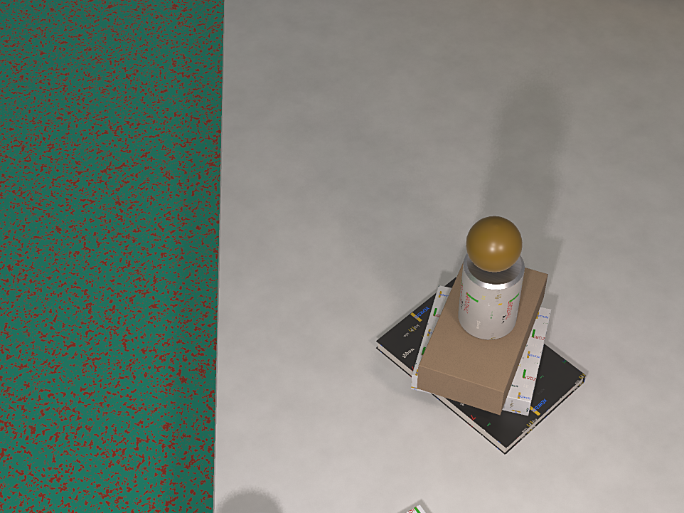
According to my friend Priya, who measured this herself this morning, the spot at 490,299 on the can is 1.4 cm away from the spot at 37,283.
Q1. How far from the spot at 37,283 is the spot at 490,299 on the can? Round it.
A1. I think there's been a mix-up: it looks like 1.4 meters, not 1.4 cm.

